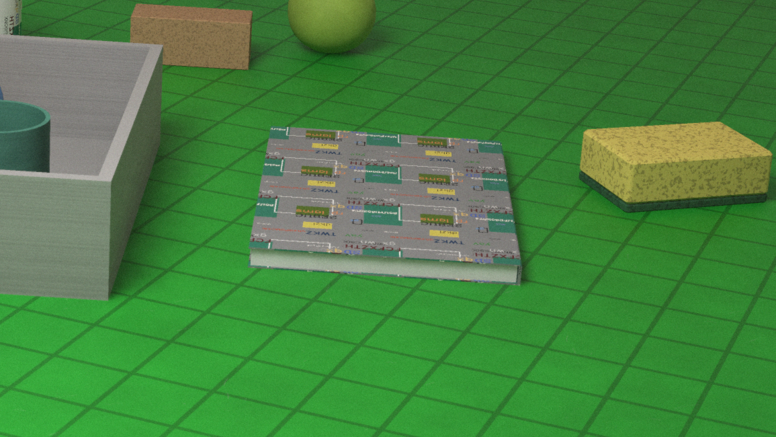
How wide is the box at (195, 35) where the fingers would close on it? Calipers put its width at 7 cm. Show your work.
True size = 7.0 cm (your figure)
So the width is 7.0 cm.
